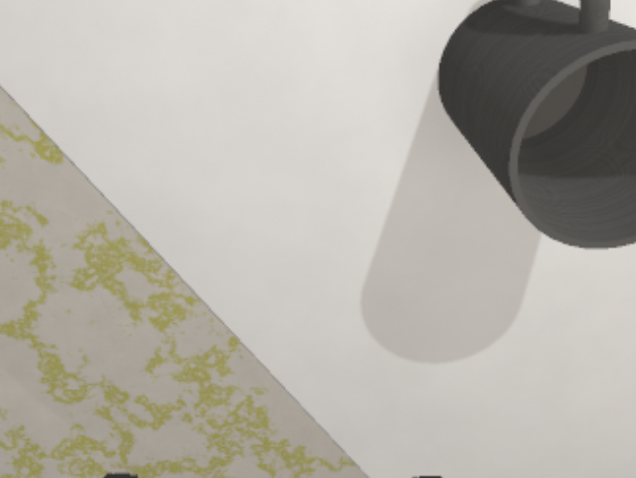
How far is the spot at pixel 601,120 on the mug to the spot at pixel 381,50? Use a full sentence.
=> A string stretched from the spot at pixel 601,120 on the mug to the spot at pixel 381,50 would measure 11.1 centimetres.
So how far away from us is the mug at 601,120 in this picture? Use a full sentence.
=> The z-distance from the camera to the mug at 601,120 is 29.6 centimetres.
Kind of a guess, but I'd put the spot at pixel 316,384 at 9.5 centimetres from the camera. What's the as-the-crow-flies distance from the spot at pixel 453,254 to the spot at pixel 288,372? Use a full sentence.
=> In the real scene, the spot at pixel 453,254 and the spot at pixel 288,372 are separated by 13 centimetres, point to point.
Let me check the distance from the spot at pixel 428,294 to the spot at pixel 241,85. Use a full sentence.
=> Taking depth into account, the spot at pixel 428,294 and the spot at pixel 241,85 are 16.8 centimetres apart.
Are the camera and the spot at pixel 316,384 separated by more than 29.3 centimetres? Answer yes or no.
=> yes
